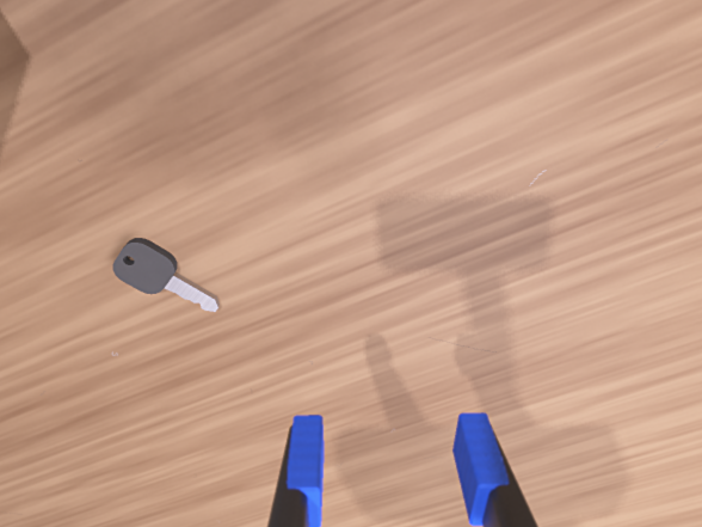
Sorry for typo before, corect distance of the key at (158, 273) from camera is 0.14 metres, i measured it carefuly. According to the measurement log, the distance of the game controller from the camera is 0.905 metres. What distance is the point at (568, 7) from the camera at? 0.107 metres
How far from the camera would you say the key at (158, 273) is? 0.14 metres
